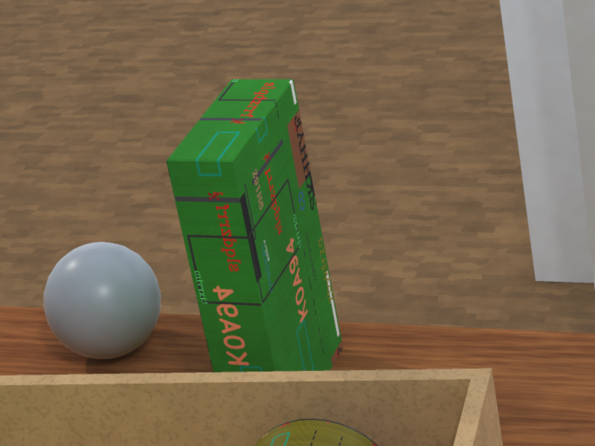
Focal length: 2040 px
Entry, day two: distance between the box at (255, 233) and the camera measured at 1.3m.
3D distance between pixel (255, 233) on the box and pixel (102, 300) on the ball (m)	0.189
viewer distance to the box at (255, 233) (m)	1.3
